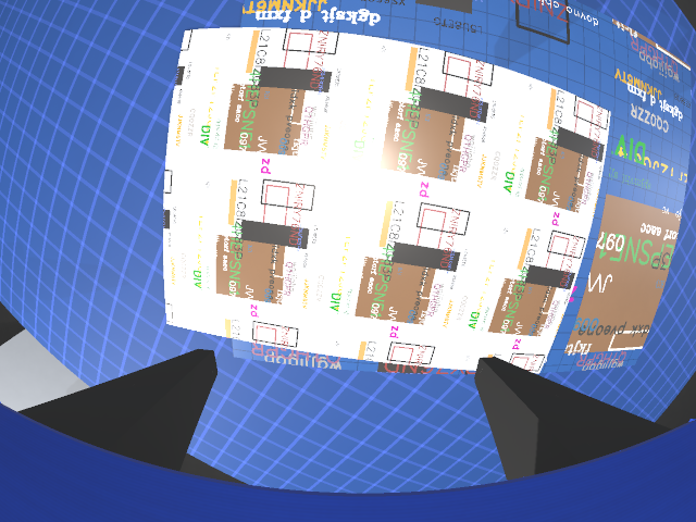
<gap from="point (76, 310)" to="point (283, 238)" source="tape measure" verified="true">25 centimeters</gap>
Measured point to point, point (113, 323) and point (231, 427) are 16 centimeters apart.
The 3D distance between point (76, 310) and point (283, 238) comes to 25 centimeters.
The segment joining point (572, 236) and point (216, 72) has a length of 30.8 centimeters.
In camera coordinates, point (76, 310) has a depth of 27.3 centimeters.
